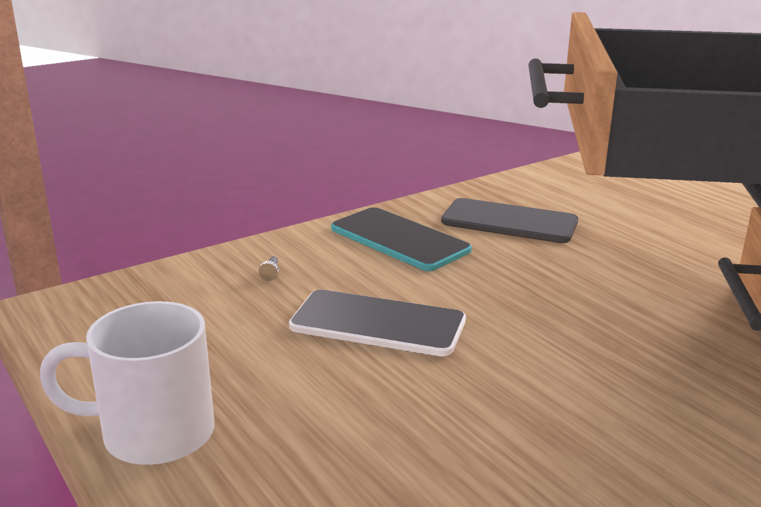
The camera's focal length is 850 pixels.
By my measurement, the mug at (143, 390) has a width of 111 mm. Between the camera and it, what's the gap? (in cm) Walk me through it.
Actual span ≈ 11.1 cm (given)
Edge pixels: (45, 393), (209, 377)
Span in pixels = √((209 − 45)² + (393 − 377)²) = 165 px
Depth = focal length × actual span / span in pixels = 850 × 11.1 / 165 = 57.2 cm
